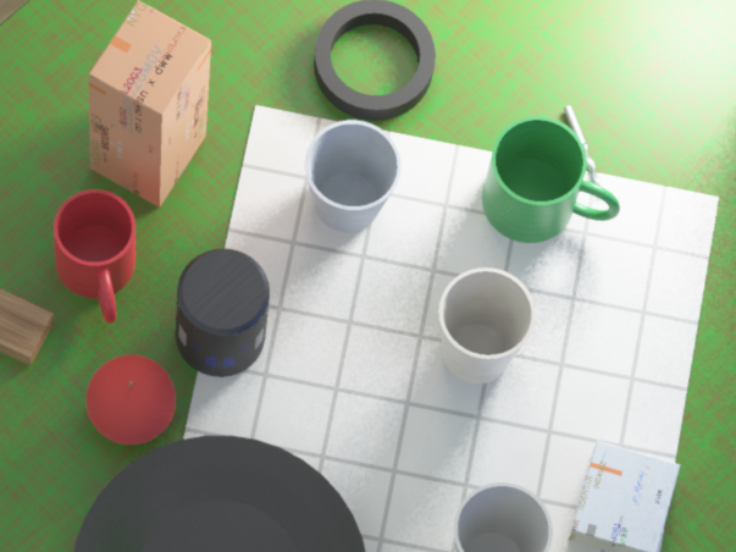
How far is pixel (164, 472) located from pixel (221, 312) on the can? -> 0.5 ft
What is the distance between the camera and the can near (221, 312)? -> 9.5 ft
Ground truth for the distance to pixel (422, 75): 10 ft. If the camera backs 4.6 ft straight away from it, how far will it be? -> 14.6 ft
